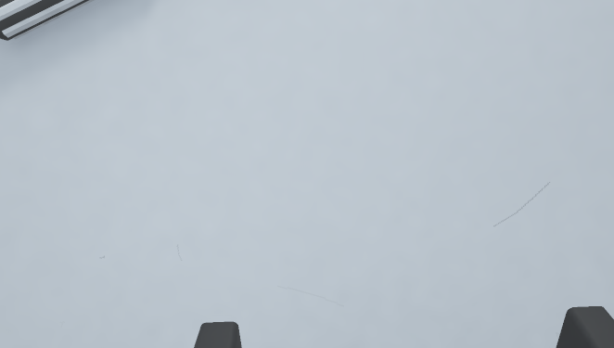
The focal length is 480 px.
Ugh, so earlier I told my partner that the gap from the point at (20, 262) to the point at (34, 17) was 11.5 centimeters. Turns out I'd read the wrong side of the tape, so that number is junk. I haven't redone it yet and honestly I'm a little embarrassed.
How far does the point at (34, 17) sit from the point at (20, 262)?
about 8.7 centimeters
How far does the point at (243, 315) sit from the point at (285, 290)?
about 1.6 centimeters
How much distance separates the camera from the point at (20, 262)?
about 16.7 centimeters
